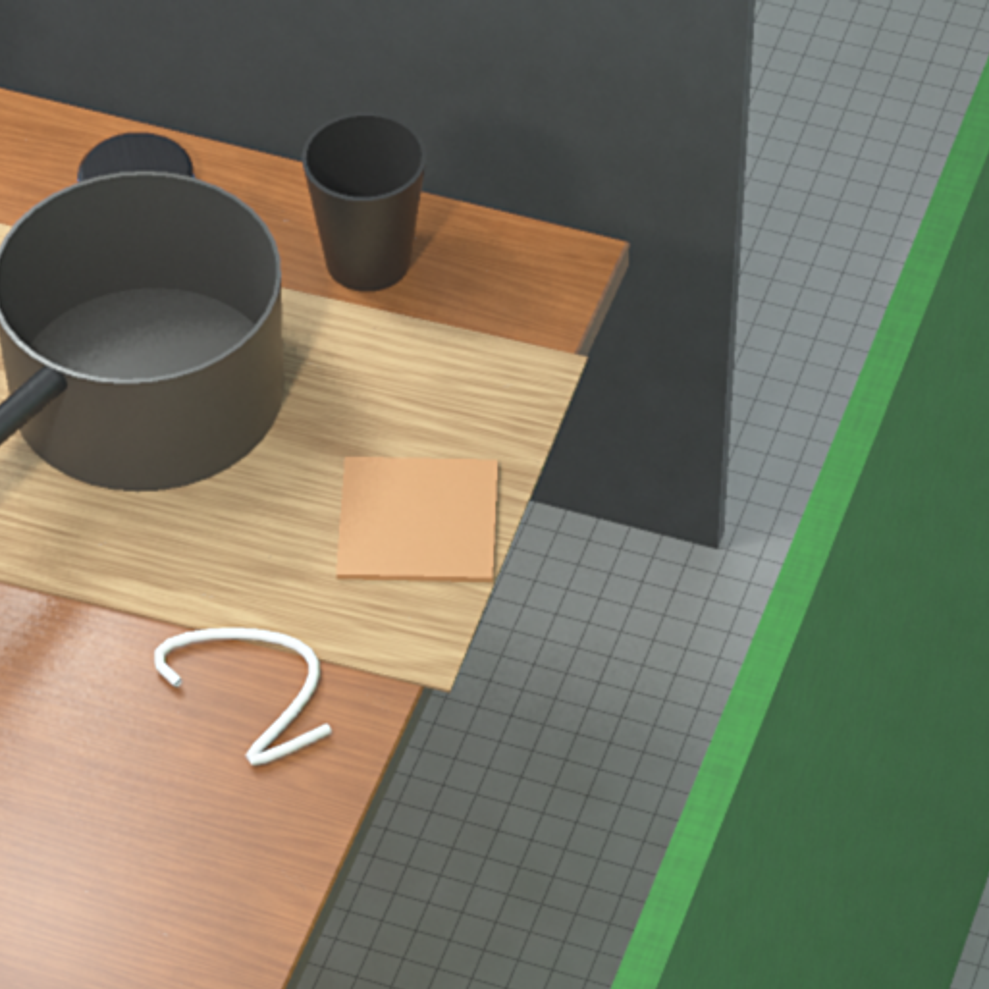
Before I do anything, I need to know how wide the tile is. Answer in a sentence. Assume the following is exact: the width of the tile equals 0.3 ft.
Width-wise, the tile comes in at 0.3 ft.
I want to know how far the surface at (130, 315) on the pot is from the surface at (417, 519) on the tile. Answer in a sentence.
Taking depth into account, the surface at (130, 315) on the pot and the surface at (417, 519) on the tile are 0.8 ft apart.
